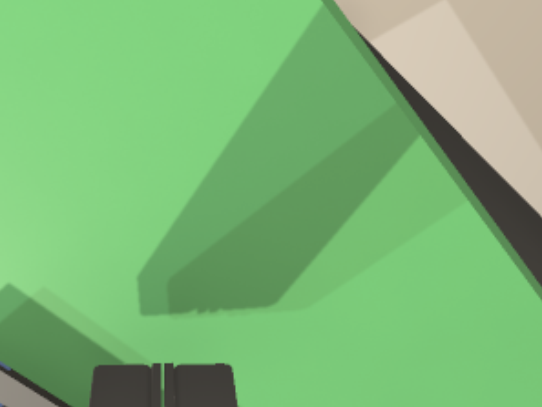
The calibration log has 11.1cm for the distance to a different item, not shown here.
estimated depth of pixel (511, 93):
103.3cm.
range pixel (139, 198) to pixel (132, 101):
2.3cm.
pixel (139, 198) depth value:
13.6cm.
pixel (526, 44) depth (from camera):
98.9cm.
